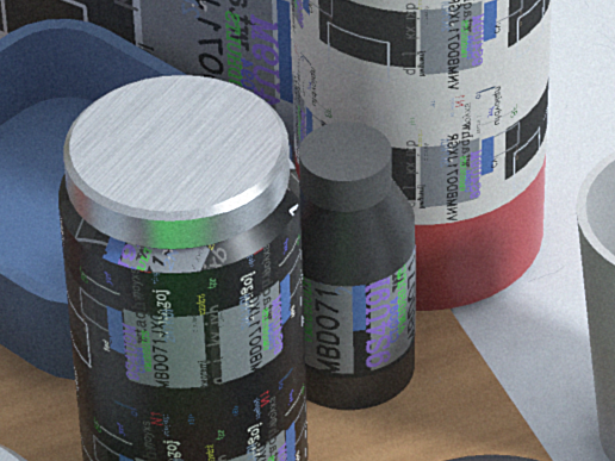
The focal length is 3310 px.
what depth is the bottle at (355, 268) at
Roughly 107.7 centimetres.
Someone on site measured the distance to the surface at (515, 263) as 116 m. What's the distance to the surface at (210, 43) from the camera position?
Looks like 119.6 centimetres.
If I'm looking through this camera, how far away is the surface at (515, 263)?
About 116 centimetres, going by the photo. Is 116 m a typo?
